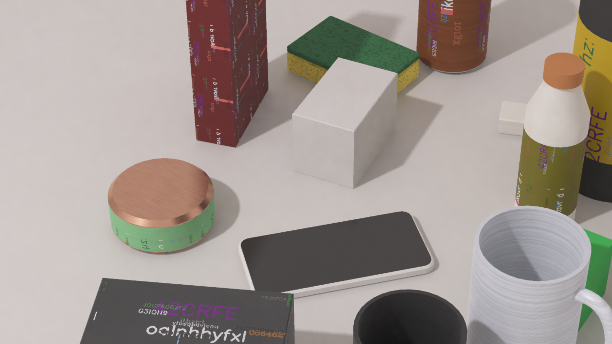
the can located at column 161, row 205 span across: 8.3 centimeters
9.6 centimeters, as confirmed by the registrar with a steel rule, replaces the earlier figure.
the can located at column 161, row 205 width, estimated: 9.6 centimeters
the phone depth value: 124.6 centimeters
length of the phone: 16.9 centimeters
